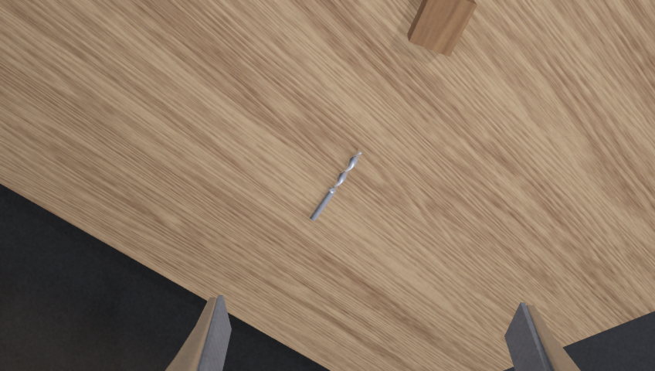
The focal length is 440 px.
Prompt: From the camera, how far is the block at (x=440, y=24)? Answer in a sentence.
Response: The depth of the block at (x=440, y=24) is 28.7 cm.

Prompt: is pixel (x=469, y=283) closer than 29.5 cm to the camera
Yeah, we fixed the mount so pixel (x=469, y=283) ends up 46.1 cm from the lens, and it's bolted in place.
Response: No

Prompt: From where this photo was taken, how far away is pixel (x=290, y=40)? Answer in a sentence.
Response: Pixel (x=290, y=40) has a depth from the camera of 31.6 cm.

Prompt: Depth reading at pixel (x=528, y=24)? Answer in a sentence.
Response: In camera coordinates, pixel (x=528, y=24) has a depth of 29.8 cm.

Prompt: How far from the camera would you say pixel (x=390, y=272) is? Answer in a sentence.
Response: Along the camera's viewing axis, pixel (x=390, y=272) is 45.9 cm out.

